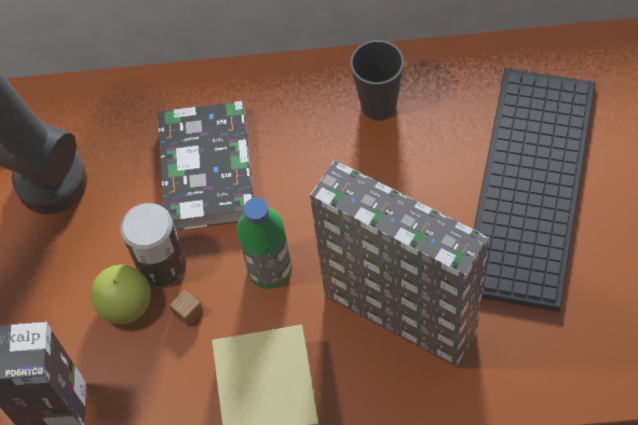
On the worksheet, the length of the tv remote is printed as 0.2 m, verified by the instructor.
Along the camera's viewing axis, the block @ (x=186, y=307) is 1.6 m out.
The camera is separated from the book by 1.7 m.
